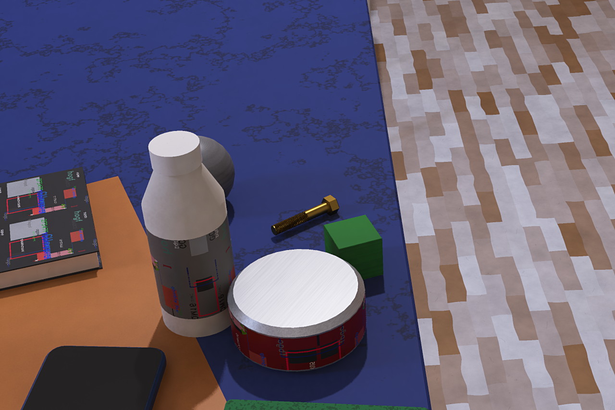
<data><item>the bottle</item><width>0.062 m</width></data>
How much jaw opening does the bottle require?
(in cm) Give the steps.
True size = 6.2 cm (as stated)
So the width is 6.2 cm.
